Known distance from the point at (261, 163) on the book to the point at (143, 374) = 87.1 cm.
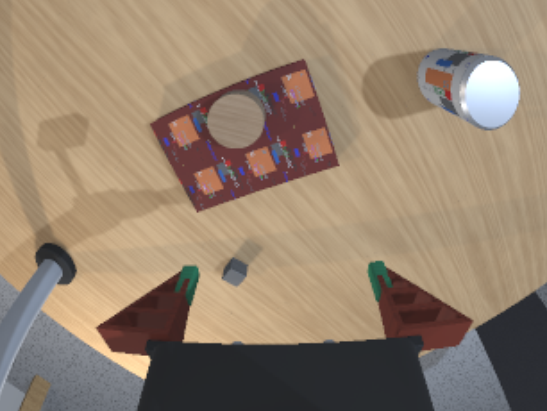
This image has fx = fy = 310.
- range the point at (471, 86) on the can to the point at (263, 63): 28.9 cm.
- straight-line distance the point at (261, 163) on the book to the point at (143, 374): 87.1 cm.
